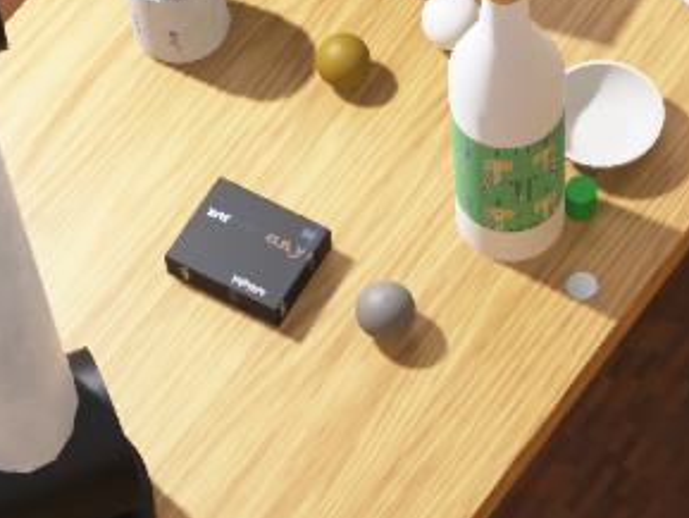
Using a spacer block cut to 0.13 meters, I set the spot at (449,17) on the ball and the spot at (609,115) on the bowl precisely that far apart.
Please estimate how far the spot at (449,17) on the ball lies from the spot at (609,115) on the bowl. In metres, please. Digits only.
0.13
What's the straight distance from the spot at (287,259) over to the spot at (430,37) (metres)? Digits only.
0.2
